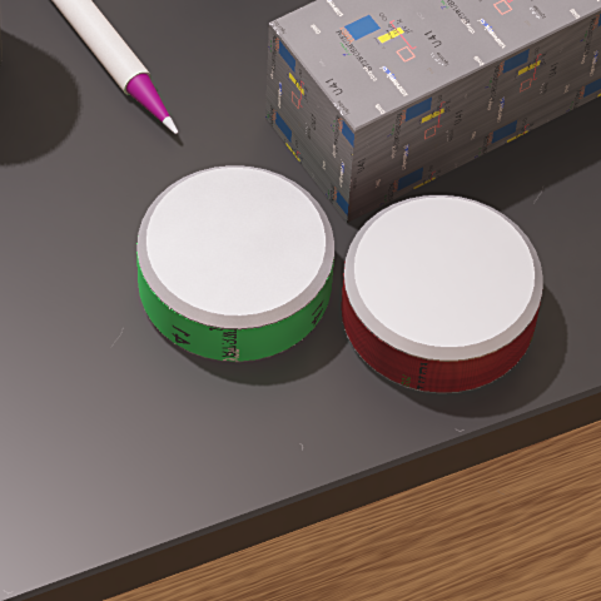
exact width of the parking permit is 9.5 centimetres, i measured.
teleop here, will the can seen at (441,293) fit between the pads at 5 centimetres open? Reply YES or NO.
NO

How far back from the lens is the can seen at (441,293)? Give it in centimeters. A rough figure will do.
Along the camera's viewing axis, the can seen at (441,293) is 113 centimetres out.

